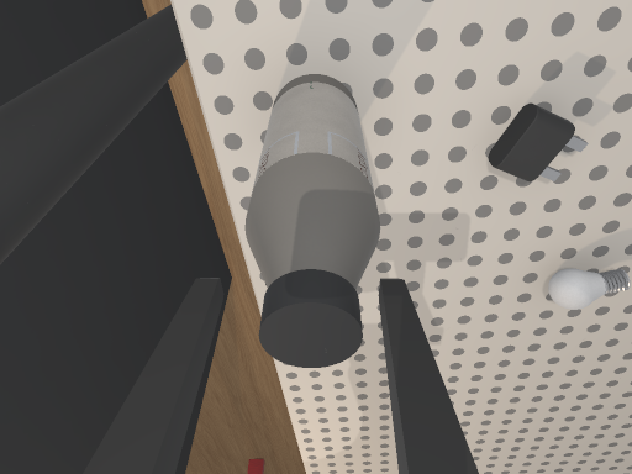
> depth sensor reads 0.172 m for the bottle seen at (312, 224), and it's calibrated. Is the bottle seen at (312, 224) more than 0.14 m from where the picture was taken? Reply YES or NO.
YES
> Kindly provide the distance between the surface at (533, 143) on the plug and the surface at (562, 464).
I get 0.674 m.
